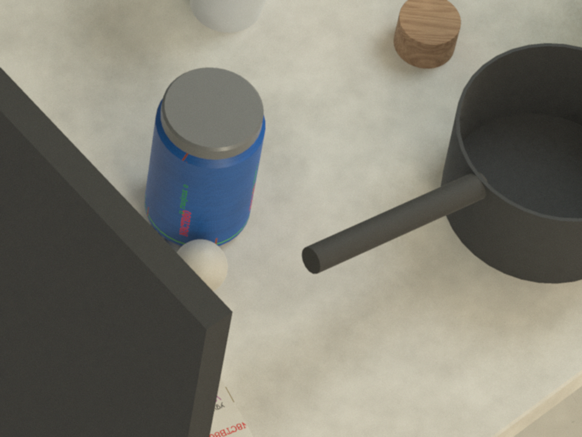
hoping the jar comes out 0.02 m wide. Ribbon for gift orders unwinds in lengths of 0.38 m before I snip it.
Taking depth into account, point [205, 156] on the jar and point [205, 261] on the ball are 0.1 m apart.
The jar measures 0.08 m across.
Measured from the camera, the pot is 2.65 m away.
